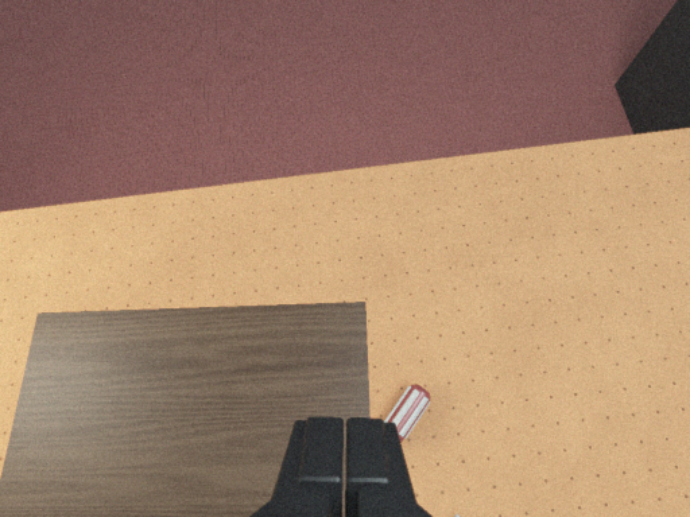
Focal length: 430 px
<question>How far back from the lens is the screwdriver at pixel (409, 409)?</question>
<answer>Approx. 344 mm.</answer>
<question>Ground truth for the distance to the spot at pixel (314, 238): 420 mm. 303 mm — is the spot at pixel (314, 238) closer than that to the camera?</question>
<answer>No.</answer>
